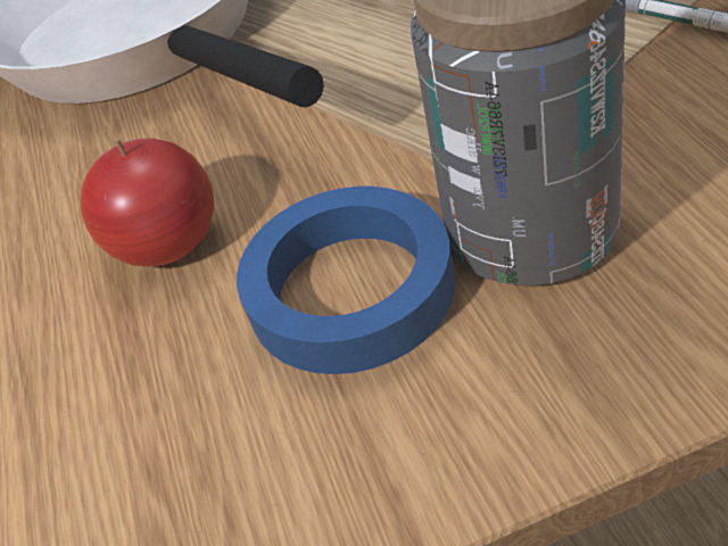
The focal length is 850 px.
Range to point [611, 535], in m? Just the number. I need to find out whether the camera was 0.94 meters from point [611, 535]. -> 1.16
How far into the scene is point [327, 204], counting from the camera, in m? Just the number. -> 0.45
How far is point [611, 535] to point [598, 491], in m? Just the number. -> 0.9
